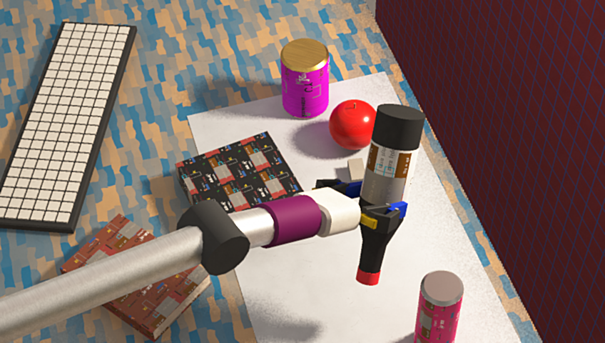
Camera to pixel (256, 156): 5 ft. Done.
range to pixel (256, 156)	5 ft
